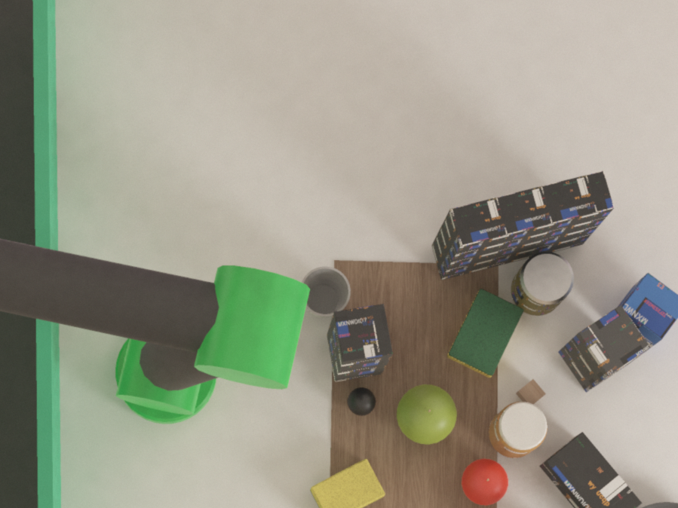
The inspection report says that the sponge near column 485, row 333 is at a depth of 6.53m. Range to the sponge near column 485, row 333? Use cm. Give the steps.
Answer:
Distance from the camera: about 653.0 cm, as given
No estimate is needed, so the answer is 653.0 cm.
